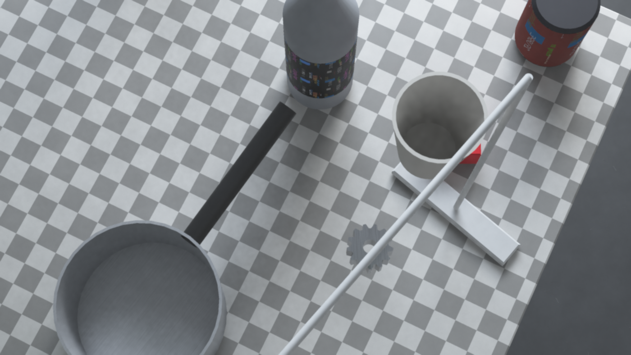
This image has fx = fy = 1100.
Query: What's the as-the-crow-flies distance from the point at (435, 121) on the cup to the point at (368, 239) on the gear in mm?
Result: ~166 mm
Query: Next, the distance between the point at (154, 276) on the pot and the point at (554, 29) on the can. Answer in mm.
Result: 506 mm or so.
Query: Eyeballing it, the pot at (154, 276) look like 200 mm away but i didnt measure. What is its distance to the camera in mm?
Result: Maybe 1208 mm.
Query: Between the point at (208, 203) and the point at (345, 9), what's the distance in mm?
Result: They're about 244 mm apart.
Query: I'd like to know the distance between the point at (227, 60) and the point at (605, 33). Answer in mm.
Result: I'd say 440 mm.
